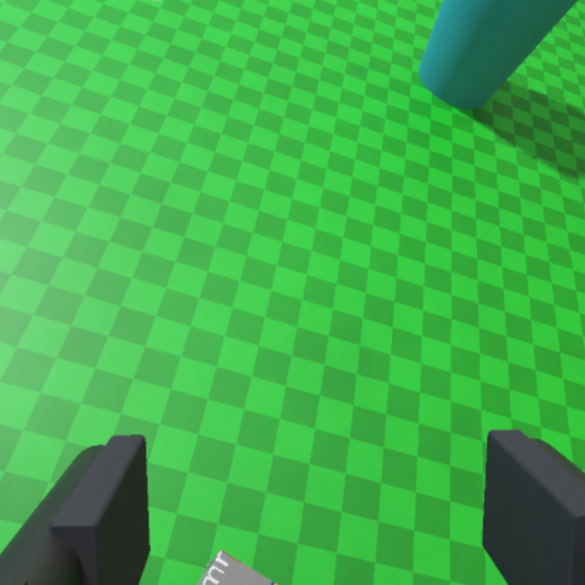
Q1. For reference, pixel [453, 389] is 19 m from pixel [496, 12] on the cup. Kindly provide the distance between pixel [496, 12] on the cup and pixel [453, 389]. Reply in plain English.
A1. About 19.4 cm, going by the photo. Is 19 m a typo?

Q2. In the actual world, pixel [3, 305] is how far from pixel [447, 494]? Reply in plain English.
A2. ~17.4 cm

